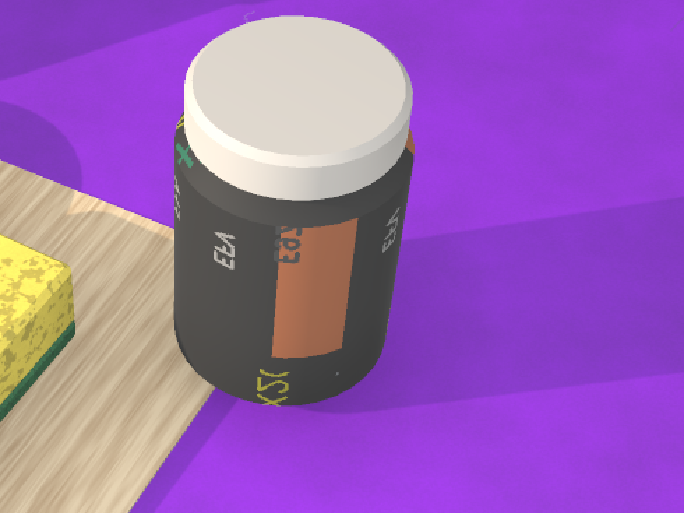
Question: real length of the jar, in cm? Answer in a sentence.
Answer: I'd put the jar at 10.7 centimetres.

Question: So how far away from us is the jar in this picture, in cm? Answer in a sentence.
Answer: It's about 39.2 centimetres away.

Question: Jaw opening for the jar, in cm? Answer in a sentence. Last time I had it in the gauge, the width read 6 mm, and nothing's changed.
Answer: About 6 centimetres, going by the photo. Is 6 mm a typo?

